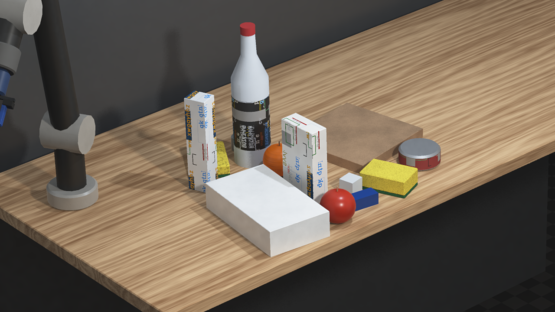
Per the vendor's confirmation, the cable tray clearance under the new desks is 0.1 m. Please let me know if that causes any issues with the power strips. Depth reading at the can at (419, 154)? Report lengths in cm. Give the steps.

Physical size ≈ 8.3 cm
Edges: (398, 154), (440, 154)
Size in pixels = 440 - 398 = 42 px
Focal length ≈ 2290 px
Distance = focal length · physical size / size in pixels = 2290 · 8.3 / 42 = 452.5 cm
